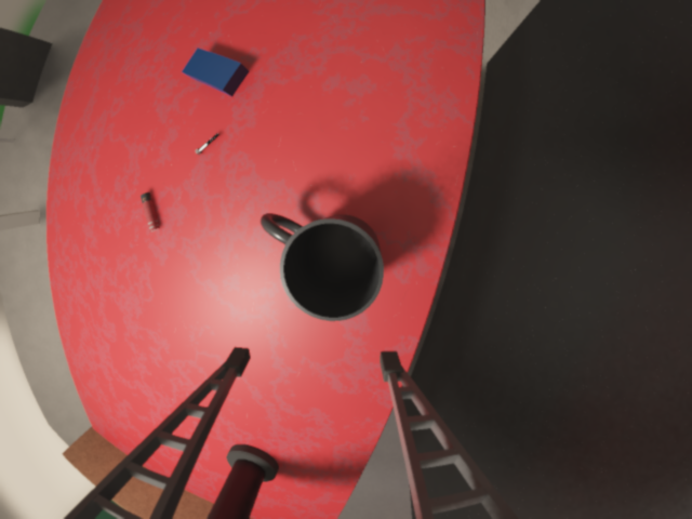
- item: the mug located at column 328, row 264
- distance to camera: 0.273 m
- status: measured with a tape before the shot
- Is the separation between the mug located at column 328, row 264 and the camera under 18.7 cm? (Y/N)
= N
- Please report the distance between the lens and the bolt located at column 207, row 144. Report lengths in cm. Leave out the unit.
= 25.7
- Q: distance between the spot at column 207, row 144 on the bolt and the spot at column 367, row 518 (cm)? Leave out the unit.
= 226.7
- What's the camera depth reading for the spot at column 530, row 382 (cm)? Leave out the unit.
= 34.1
